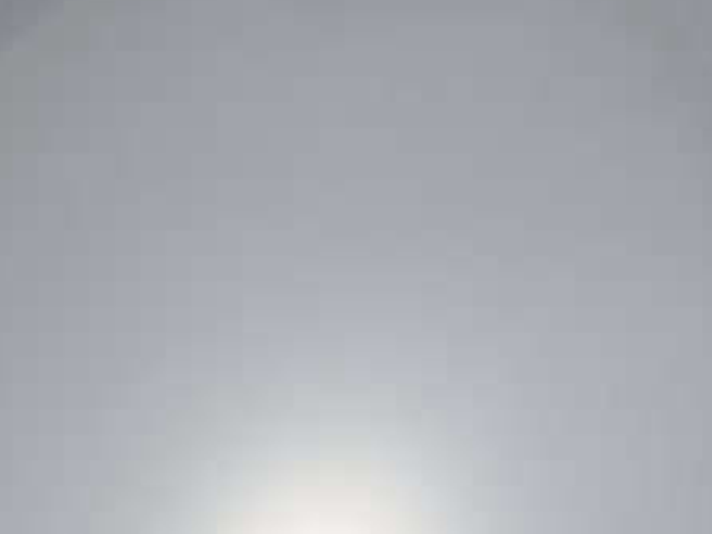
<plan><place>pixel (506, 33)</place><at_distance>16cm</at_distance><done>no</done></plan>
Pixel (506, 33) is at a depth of 18.1cm.
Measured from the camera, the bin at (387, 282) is 19.4cm away.
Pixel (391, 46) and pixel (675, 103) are 5.5cm apart.
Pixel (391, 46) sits 18.5cm from the camera.
